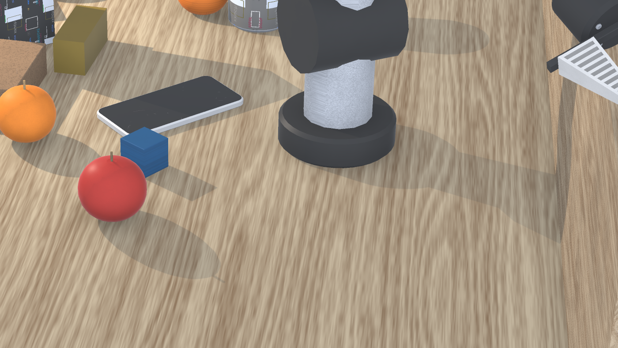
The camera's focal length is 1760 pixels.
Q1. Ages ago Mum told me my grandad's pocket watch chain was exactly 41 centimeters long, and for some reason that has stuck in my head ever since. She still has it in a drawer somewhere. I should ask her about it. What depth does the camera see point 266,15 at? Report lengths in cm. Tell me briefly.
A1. 214 centimeters.

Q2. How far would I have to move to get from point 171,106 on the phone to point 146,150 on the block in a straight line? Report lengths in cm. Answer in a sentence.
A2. The distance is about 15 centimeters.

